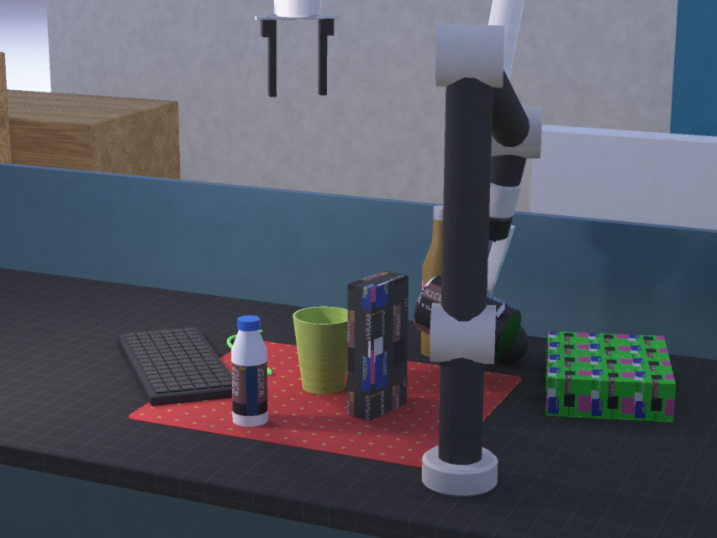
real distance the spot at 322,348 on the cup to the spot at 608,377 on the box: 0.4 metres
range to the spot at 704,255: 2.4 metres
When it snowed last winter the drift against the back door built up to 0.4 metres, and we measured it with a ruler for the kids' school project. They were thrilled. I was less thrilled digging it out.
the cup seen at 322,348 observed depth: 2 metres
